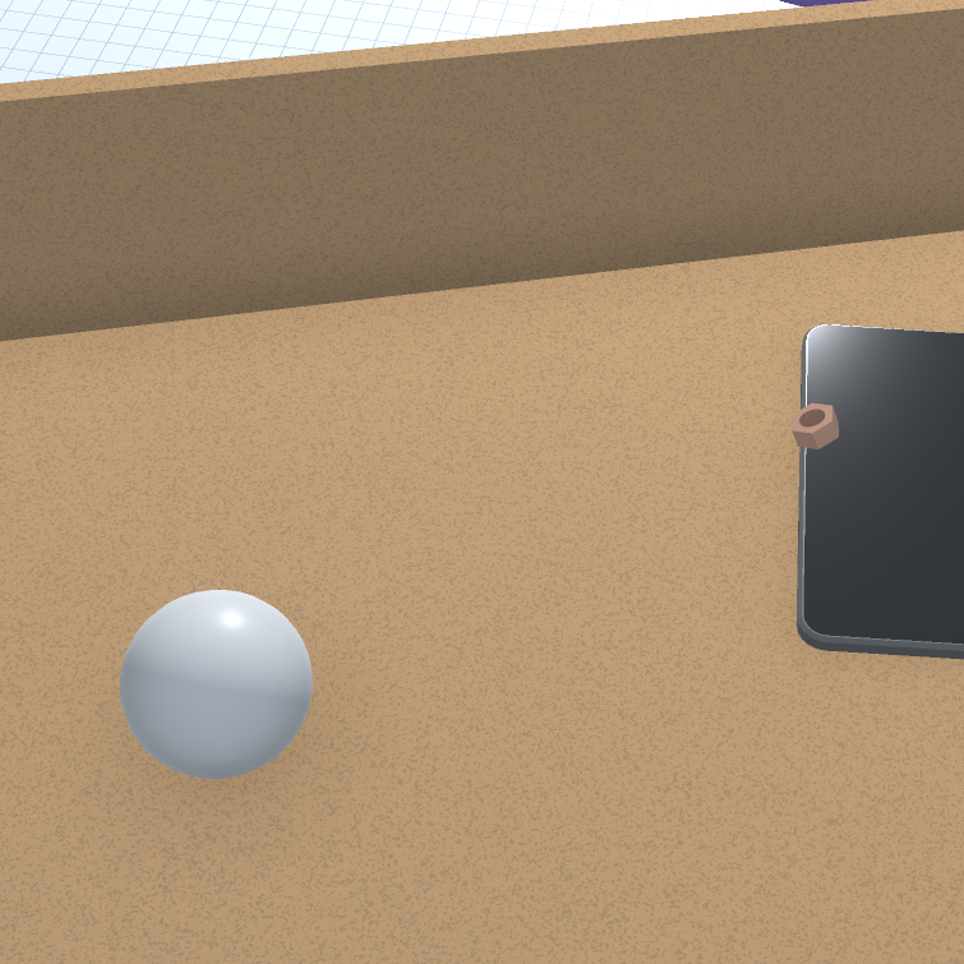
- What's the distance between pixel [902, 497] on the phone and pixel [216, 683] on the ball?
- 26.4 centimetres
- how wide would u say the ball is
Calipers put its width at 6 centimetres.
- 6 centimetres
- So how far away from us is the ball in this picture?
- 63.2 centimetres
